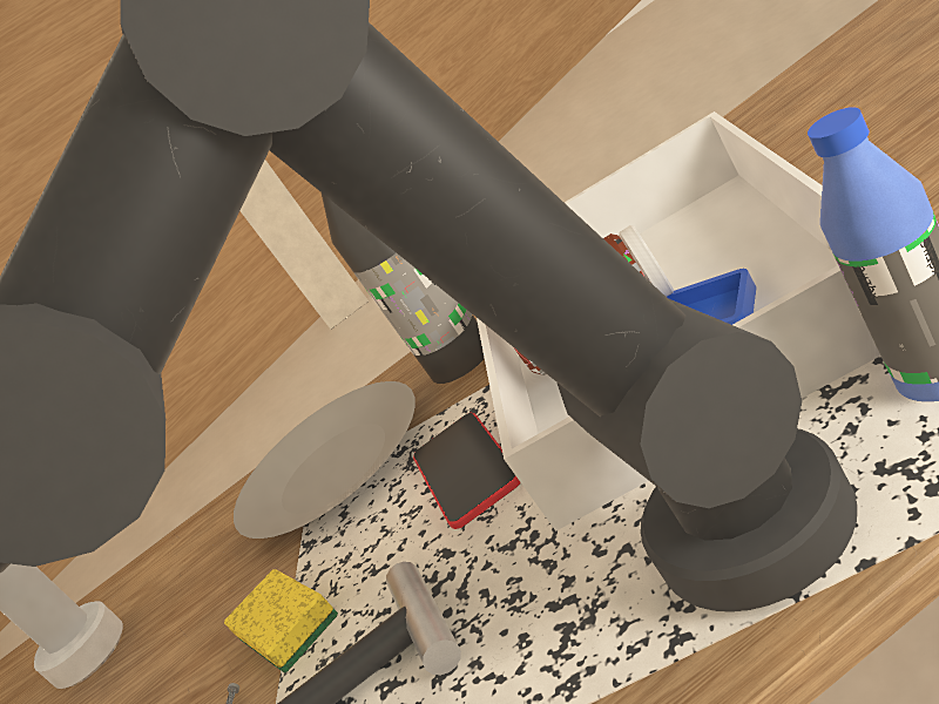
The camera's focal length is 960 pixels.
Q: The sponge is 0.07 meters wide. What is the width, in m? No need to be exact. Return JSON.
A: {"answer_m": 0.07}
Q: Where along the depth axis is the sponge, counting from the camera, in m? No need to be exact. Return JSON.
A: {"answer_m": 0.85}
